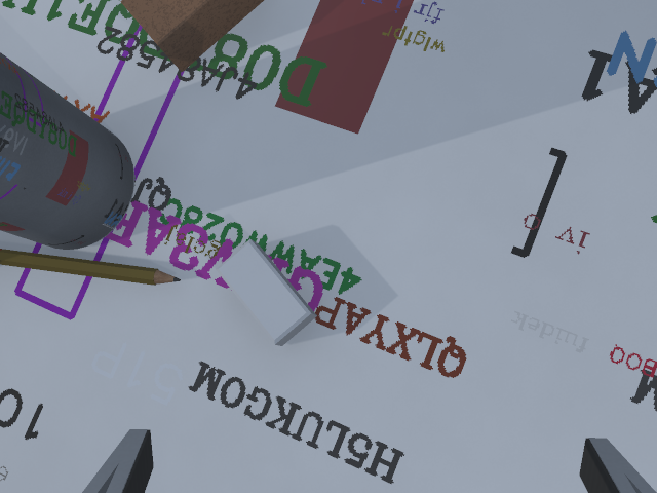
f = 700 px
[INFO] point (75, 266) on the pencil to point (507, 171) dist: 21.1 cm
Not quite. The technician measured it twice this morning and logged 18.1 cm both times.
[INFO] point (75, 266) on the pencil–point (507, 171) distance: 18.1 cm
